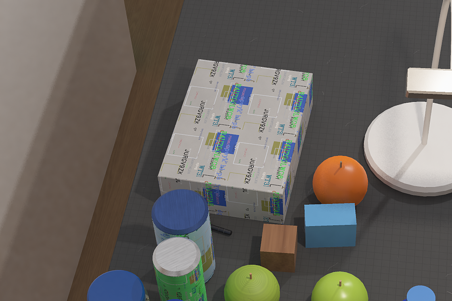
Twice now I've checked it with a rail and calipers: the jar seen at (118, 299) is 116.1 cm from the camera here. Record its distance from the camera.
116.1 cm
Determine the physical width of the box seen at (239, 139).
16.7 cm
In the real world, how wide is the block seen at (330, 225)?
6.3 cm
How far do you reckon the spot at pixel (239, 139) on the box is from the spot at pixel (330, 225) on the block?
16.9 cm
